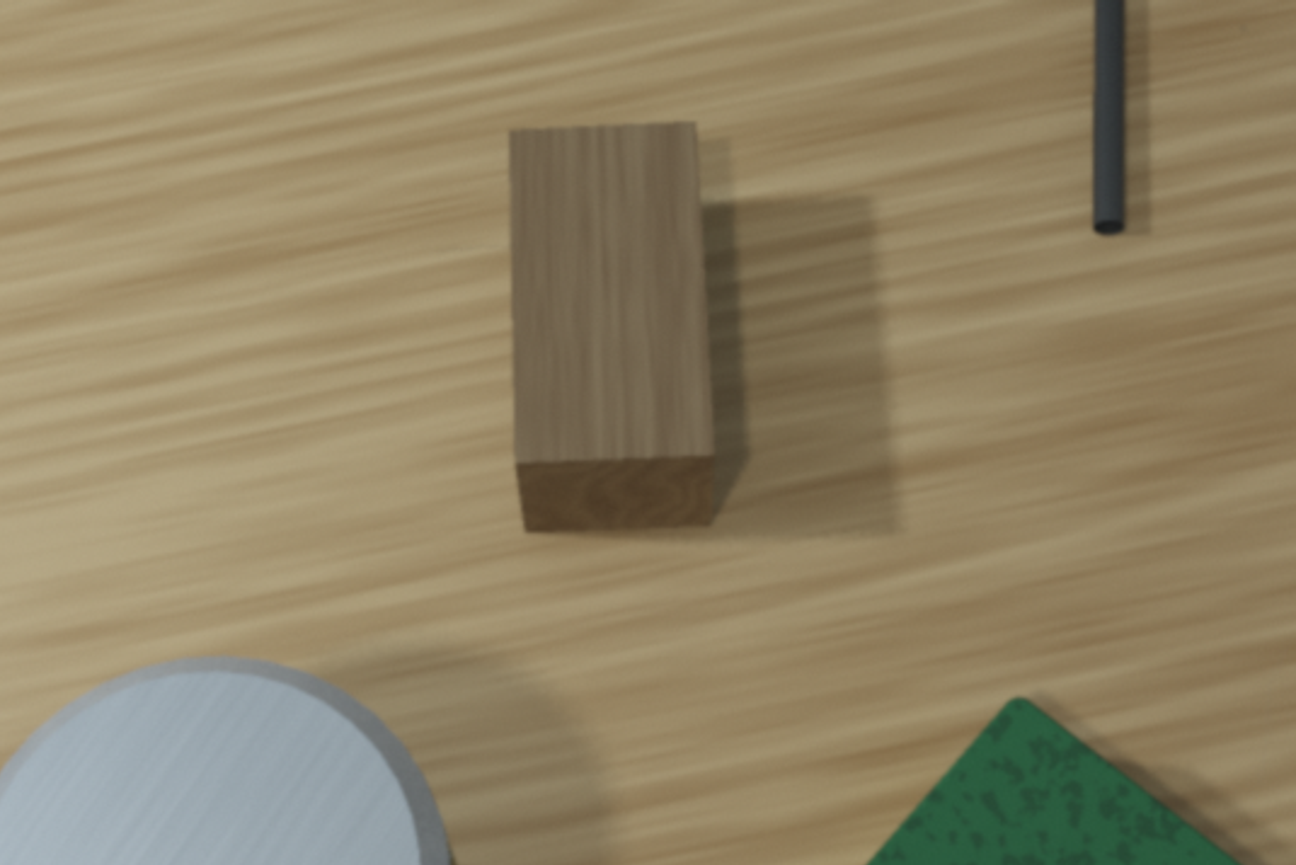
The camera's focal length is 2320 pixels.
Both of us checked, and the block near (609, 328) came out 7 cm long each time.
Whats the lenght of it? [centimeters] 7
